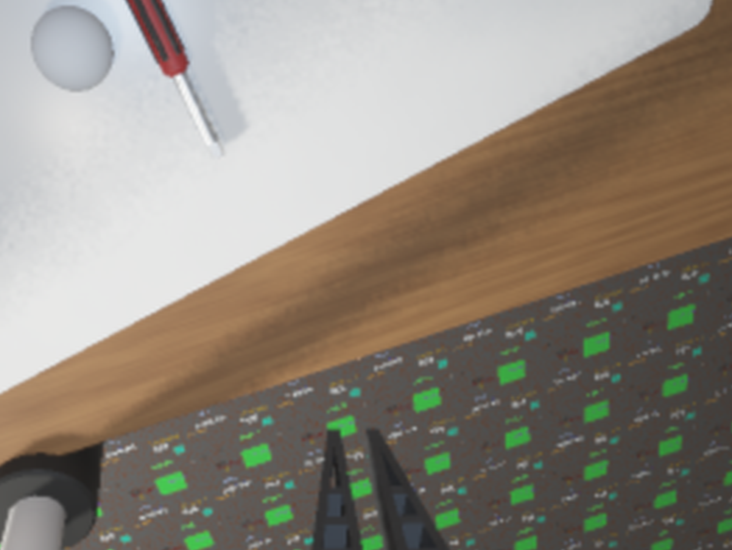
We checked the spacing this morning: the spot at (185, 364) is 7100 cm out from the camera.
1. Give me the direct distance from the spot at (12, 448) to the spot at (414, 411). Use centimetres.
139.1 cm
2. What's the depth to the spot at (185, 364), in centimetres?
That 7100 cm doesn't fit this picture. I'd estimate 43.7 cm.
